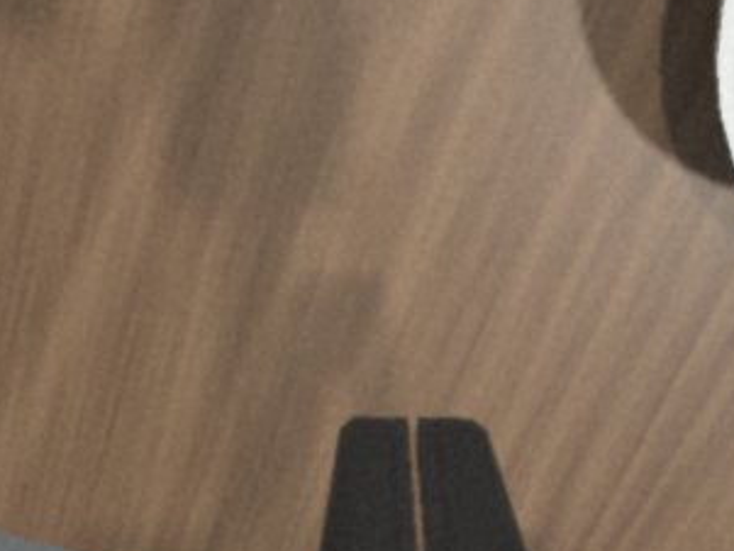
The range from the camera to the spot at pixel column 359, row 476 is 109 millimeters.
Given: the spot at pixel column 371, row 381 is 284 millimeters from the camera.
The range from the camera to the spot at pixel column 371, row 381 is 284 millimeters.
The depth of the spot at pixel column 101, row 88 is 250 millimeters.
